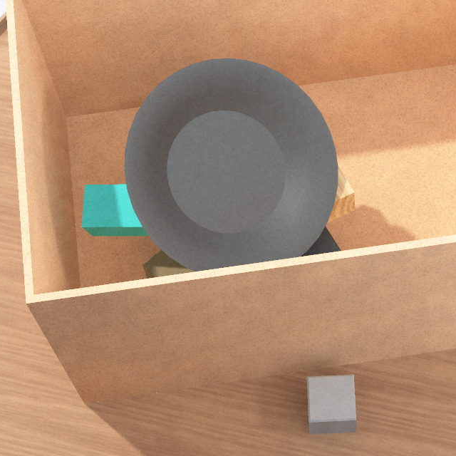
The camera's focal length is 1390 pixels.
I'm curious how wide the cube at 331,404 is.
Roughly 3.6 centimeters.
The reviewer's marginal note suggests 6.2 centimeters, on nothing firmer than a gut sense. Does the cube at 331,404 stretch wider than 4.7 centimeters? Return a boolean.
False
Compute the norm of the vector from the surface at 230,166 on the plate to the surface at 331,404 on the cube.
Roughly 19.6 centimeters.
